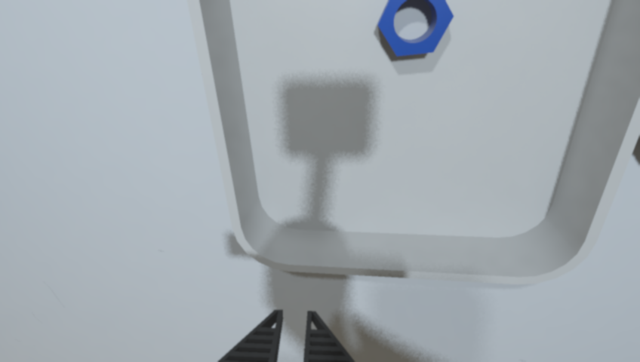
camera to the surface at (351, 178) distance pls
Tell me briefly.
Approximately 0.239 m.
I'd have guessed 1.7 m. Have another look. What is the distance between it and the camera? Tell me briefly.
0.239 m from the camera.
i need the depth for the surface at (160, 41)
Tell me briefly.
The camera is 0.215 m from the surface at (160, 41).
